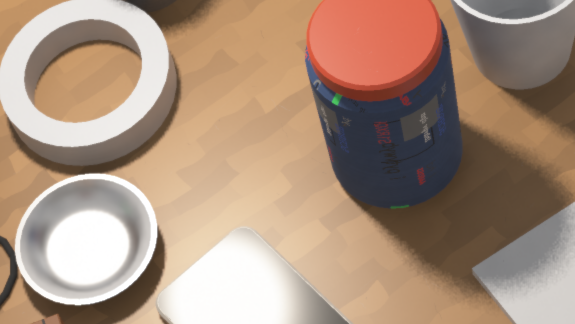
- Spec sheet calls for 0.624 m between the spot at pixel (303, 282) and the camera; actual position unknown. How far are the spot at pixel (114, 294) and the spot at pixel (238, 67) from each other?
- 0.176 m
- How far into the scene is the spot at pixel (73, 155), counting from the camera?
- 1.116 m
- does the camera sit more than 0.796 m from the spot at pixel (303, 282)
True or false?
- true
